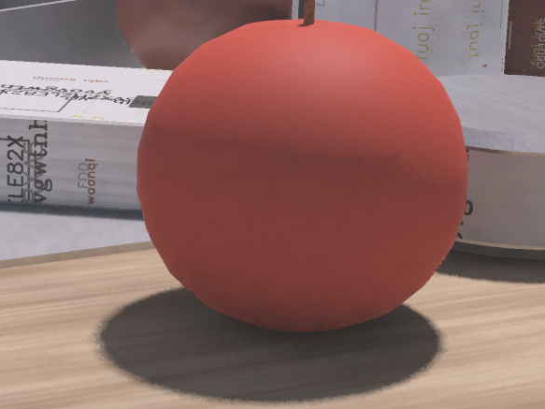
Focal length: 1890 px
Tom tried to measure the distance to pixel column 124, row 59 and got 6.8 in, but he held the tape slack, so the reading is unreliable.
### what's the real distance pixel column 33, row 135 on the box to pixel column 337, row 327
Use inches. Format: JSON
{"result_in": 5.3}

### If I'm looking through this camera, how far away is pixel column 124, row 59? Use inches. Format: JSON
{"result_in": 28.6}

